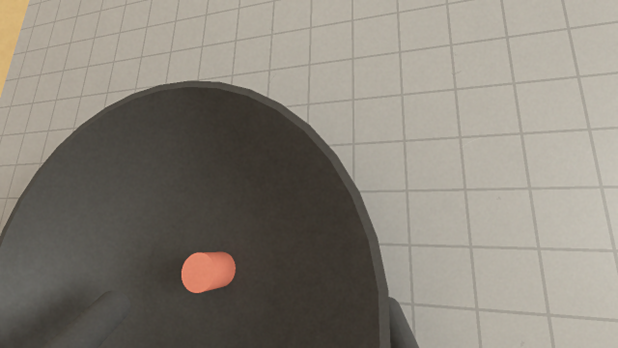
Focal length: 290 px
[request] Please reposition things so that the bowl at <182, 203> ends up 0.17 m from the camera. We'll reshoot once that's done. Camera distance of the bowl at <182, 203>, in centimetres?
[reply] The camera is 16 cm from the bowl at <182, 203>.
